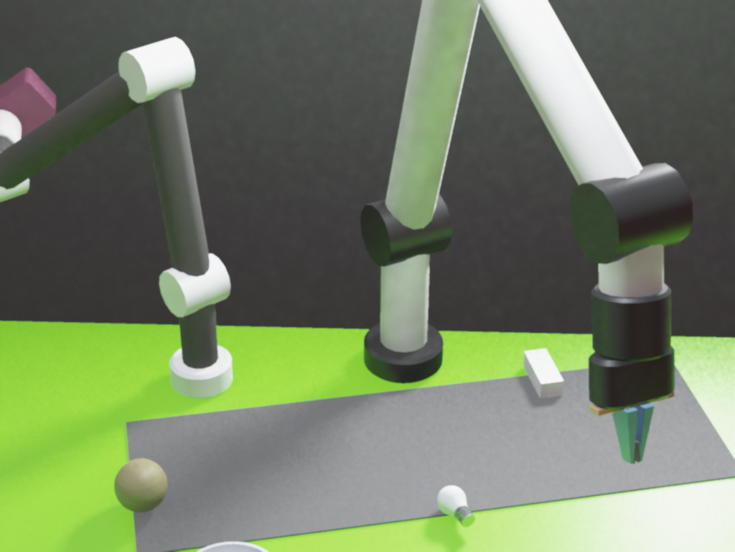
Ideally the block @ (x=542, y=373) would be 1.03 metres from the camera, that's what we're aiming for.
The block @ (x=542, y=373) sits 1.69 metres from the camera.
